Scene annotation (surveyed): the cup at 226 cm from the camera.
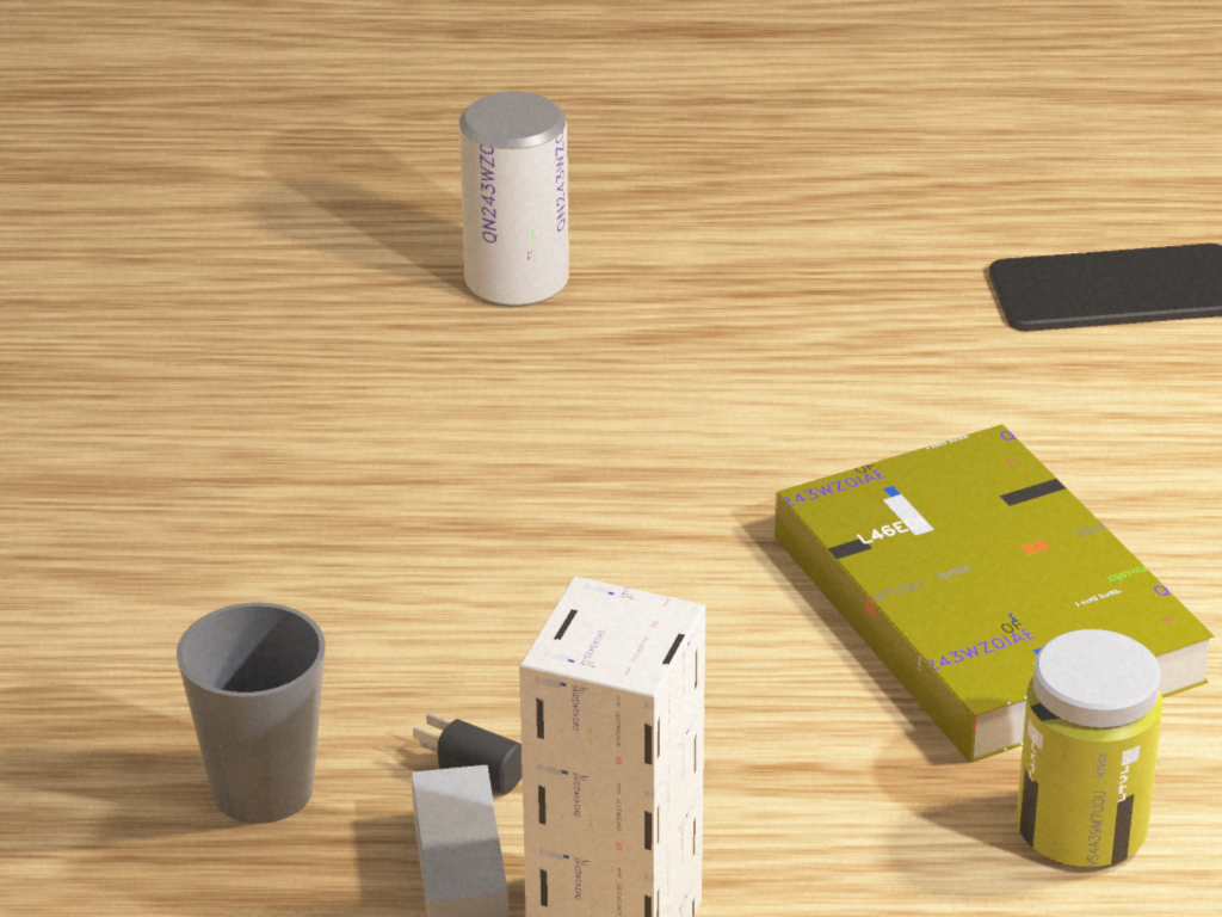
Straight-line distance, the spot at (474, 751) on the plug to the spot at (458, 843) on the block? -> 10 cm
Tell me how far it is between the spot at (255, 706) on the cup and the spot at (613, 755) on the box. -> 29 cm
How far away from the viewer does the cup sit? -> 226 cm
